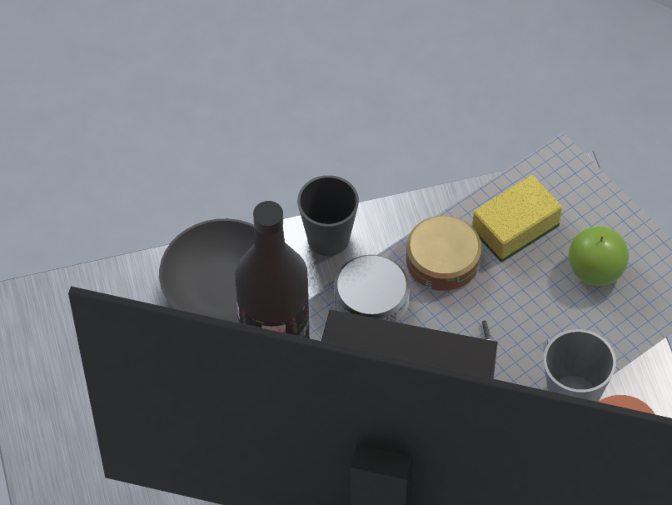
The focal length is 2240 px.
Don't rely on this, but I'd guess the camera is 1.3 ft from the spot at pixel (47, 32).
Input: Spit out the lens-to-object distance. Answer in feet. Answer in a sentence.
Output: I'd estimate 12.8 ft.
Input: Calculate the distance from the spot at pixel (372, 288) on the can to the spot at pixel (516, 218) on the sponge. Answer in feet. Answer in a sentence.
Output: They're about 0.6 ft apart.
